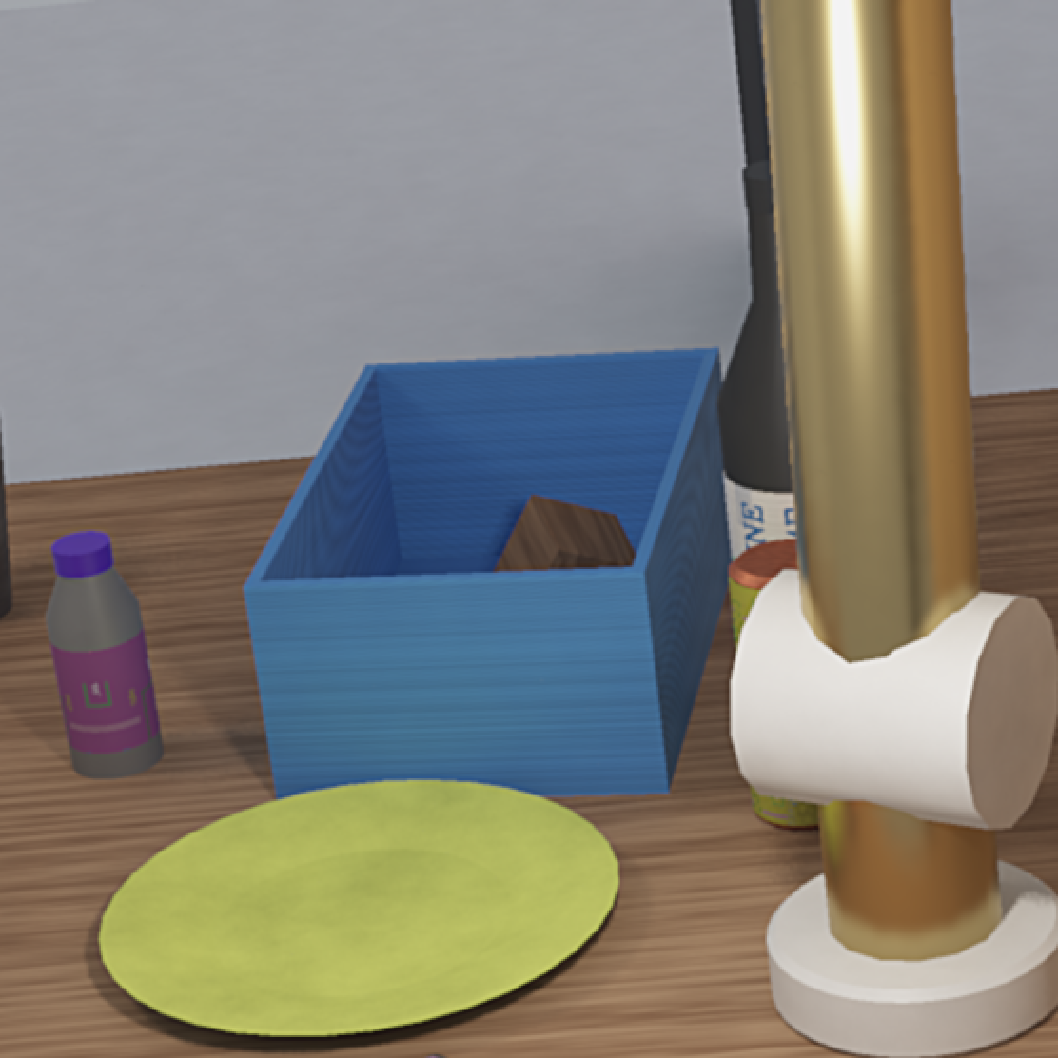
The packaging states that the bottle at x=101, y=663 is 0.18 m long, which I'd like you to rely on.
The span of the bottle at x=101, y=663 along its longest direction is 0.18 m.
